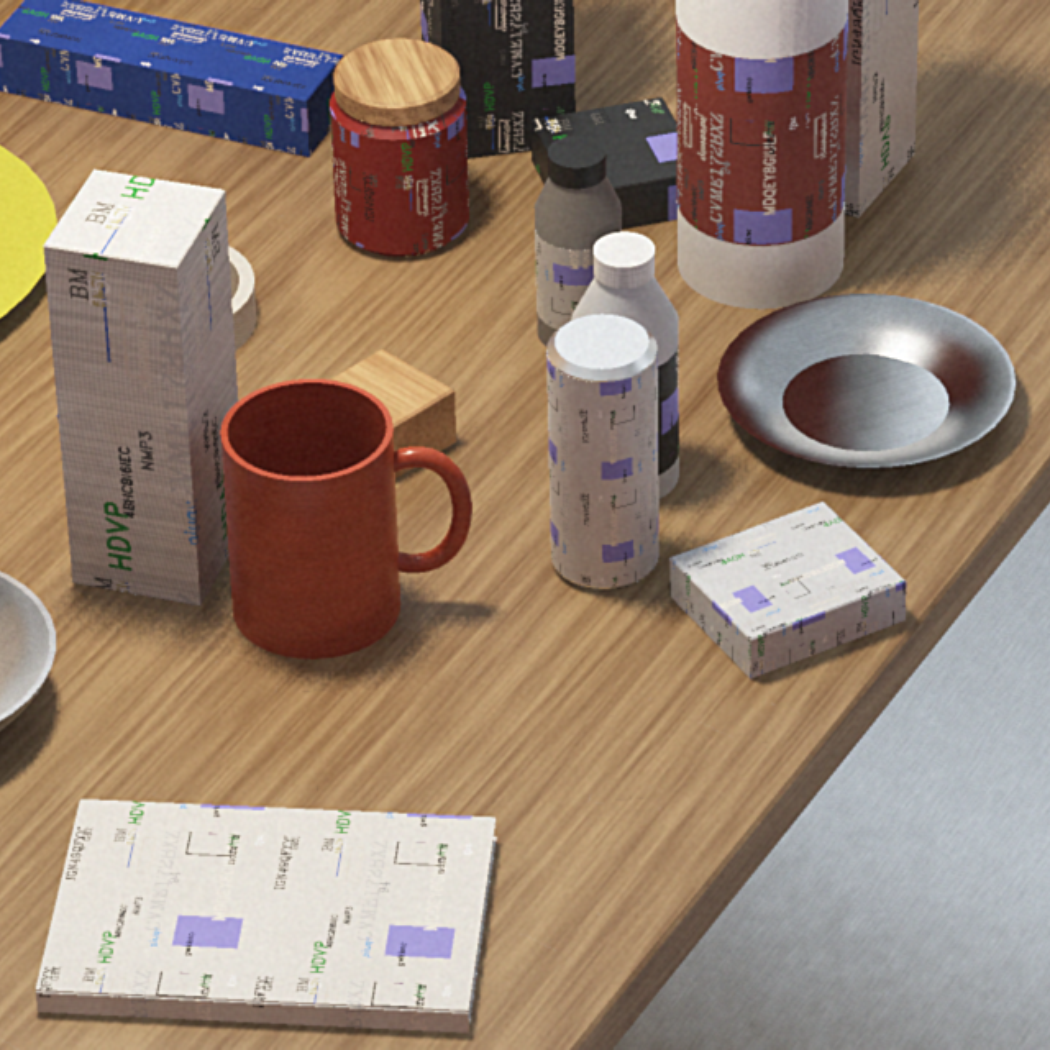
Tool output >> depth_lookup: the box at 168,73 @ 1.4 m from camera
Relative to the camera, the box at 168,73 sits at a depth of 1.4 m.
